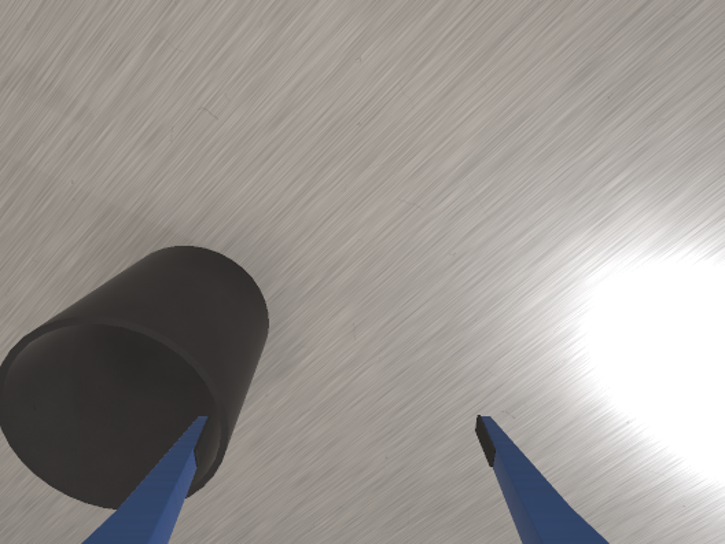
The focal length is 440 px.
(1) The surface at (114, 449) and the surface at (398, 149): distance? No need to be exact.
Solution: around 20 centimetres
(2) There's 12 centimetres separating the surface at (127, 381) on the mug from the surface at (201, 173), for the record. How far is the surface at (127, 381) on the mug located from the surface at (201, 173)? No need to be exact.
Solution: 12 centimetres
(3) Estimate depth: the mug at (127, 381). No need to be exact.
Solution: around 23 centimetres
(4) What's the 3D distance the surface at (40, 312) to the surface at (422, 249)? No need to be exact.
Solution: around 22 centimetres
